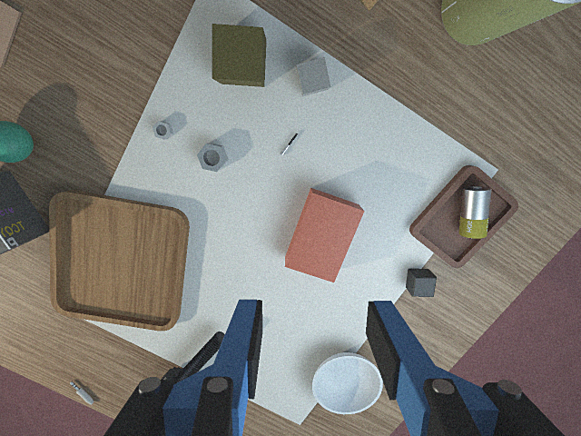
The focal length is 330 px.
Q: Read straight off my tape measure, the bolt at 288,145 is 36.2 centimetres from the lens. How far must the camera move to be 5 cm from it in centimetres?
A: That comes to 31.2 cm.
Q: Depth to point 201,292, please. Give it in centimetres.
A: 41.5 cm from the camera.
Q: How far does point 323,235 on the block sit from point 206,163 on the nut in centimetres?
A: I get 14.9 cm.
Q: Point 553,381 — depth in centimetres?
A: 149.5 cm from the camera.
